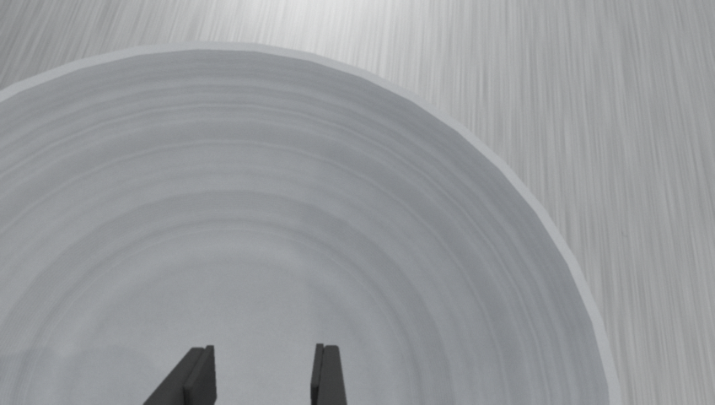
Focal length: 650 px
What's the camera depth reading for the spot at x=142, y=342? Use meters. 0.174
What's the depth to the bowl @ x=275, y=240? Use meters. 0.193
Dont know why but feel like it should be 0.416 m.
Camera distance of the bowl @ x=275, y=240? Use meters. 0.193
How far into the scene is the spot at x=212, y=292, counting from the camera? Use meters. 0.183
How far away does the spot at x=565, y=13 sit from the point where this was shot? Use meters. 0.263
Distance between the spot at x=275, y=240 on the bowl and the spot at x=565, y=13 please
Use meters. 0.157
